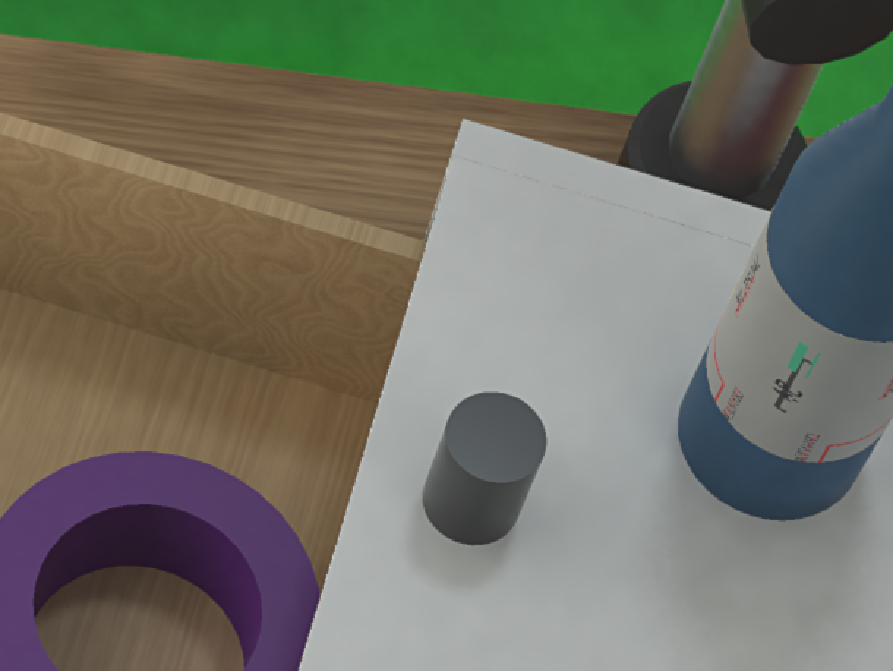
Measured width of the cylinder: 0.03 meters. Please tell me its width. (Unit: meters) 0.03 meters
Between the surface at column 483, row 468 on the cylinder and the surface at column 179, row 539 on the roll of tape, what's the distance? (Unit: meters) Around 0.18 meters
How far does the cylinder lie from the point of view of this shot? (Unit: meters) Around 1.14 meters
